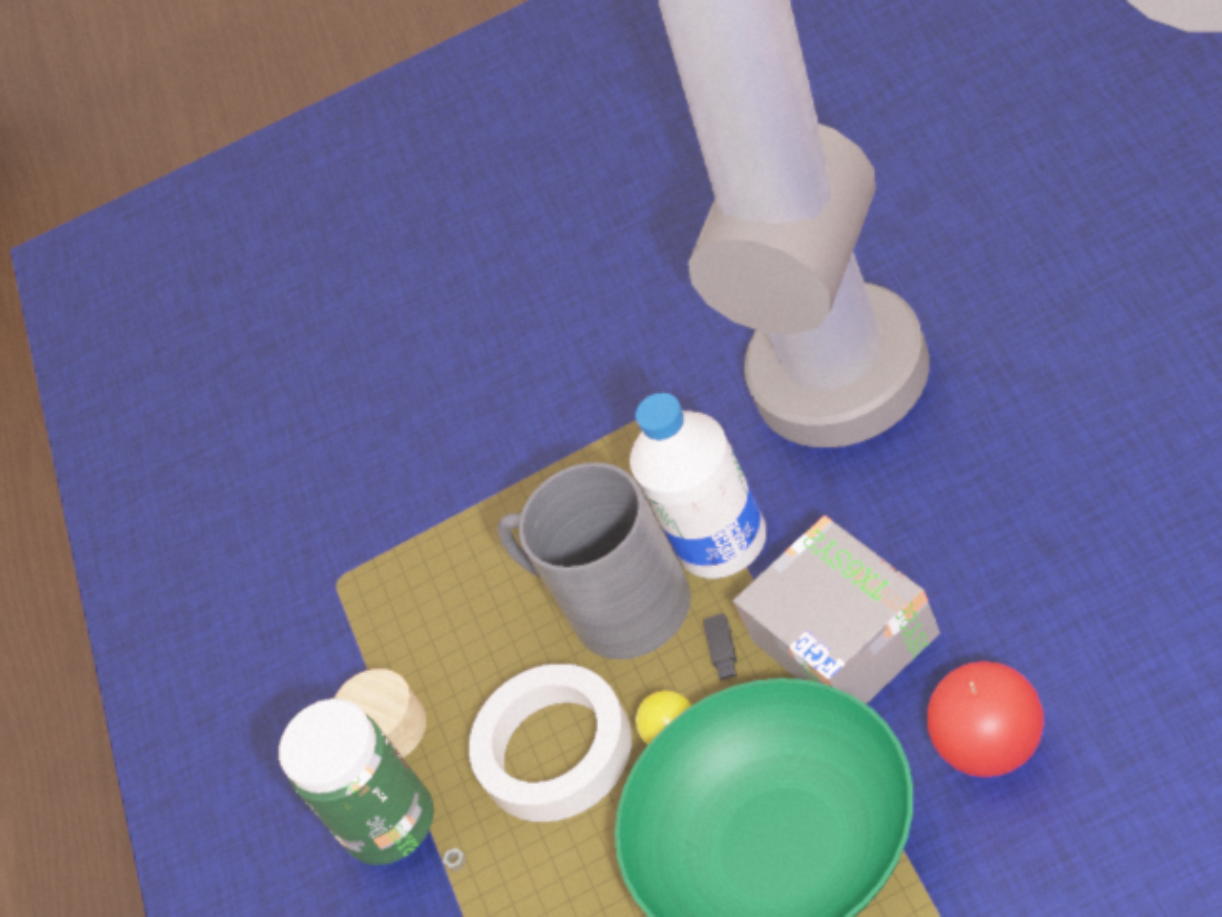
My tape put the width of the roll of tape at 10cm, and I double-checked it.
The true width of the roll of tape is 10cm.
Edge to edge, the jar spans 6cm.
